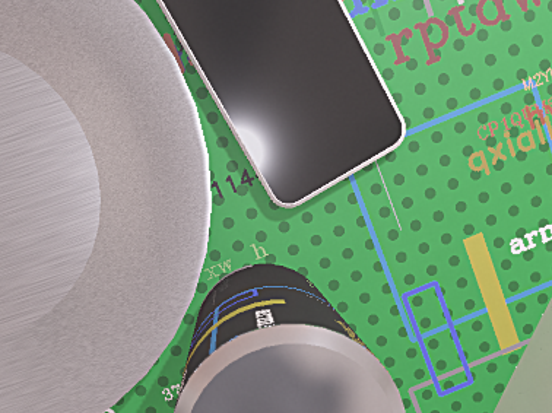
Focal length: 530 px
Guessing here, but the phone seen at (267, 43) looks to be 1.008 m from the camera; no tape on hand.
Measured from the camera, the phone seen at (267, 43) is 0.245 m away.
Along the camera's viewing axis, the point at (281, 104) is 0.247 m out.
